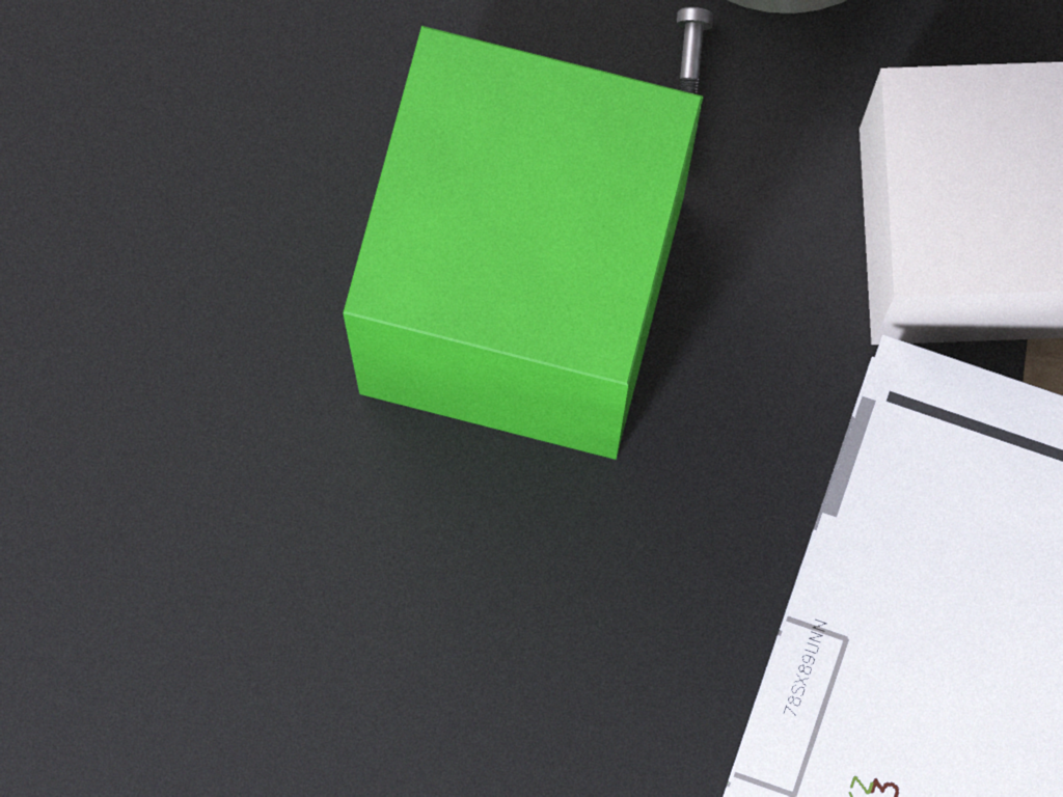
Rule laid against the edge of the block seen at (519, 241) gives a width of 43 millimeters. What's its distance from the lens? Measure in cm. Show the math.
Actual size ~ 4.3 cm (your figure)
Opposite edges: (373, 204), (661, 278)
Size in the image = sqrt((661 - 373)**2 + (278 - 204)**2) = 297 px
Focal length ~ 3760 px
Distance from the camera = focal length * actual size / size in the image = 3760 * 4.3 / 297 = 54.4 cm
